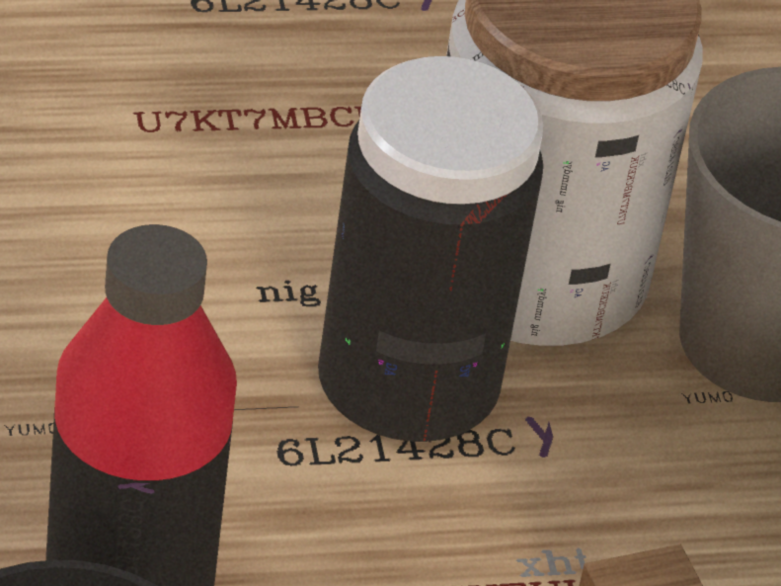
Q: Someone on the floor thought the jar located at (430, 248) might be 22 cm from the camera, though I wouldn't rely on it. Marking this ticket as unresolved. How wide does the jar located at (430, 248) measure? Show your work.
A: Distance: about 112.4 cm
Edges: (336, 234), (524, 263)
Size in the image = sqrt((524 - 336)^2 + (263 - 234)^2) = 190 px
Focal length: about 3270 px
True size = distance * size in the image / focal length = 112.4 * 190 / 3270 = 6.5 cm
